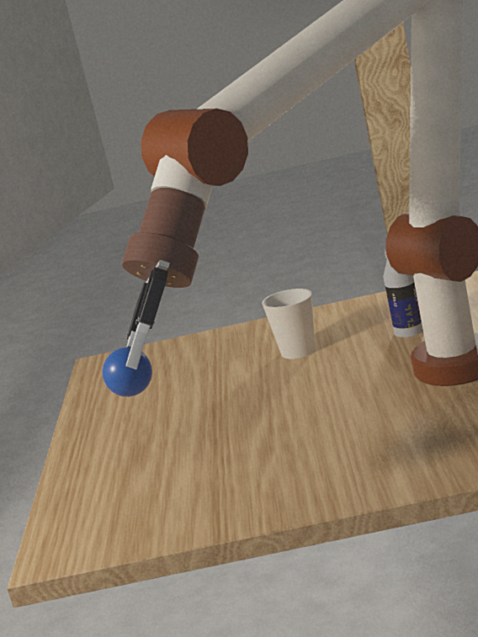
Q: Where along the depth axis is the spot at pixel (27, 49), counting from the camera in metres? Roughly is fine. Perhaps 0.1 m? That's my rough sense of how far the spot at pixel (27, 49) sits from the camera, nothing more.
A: 5.9 m
